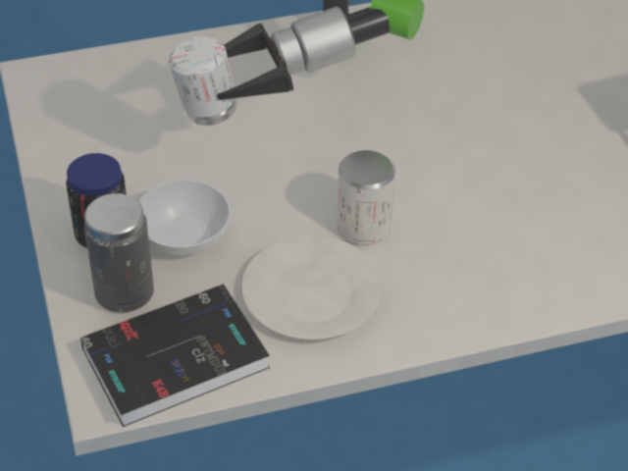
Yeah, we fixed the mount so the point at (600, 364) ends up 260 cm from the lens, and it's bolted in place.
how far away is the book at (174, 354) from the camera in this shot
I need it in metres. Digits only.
1.54
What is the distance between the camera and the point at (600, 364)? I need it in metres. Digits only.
2.6
